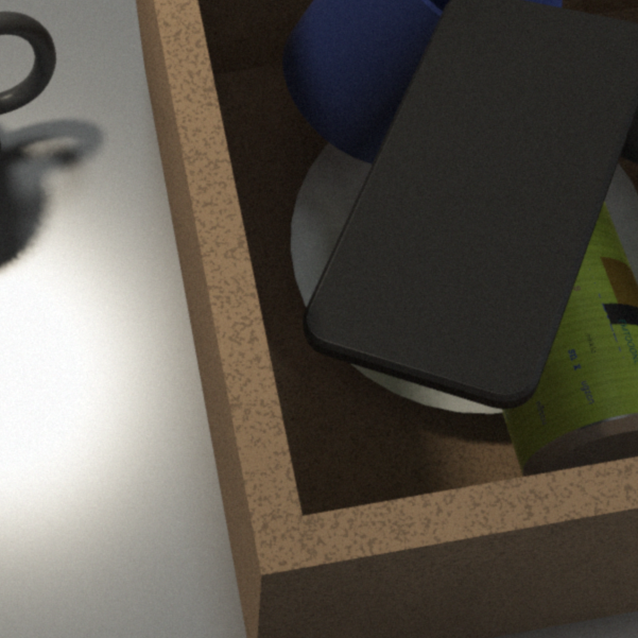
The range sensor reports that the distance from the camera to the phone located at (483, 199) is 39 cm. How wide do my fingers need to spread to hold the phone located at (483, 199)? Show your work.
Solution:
Distance = 39.0 cm, as given
Edges: (378, 152), (593, 229)
Apparent size = sqrt((593 - 378)**2 + (229 - 152)**2) = 228 px
Focal length ~ 1240 px
Actual size = distance * apparent size / focal length = 39.0 * 228 / 1240 = 7.2 cm
